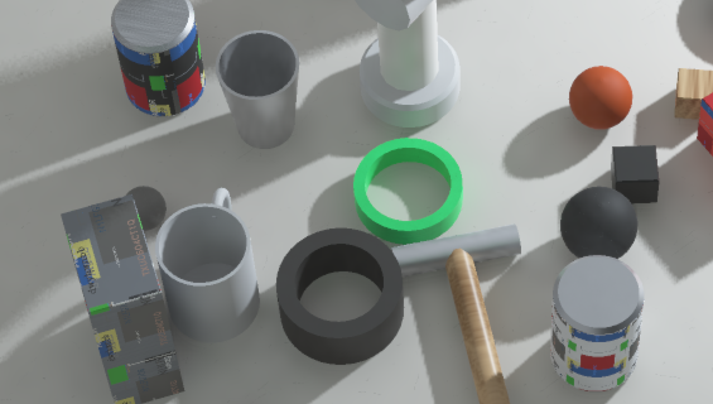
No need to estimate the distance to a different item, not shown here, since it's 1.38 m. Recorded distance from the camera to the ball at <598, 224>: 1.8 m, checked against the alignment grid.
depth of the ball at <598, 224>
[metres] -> 1.8
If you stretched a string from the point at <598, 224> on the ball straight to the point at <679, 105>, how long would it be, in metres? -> 0.15
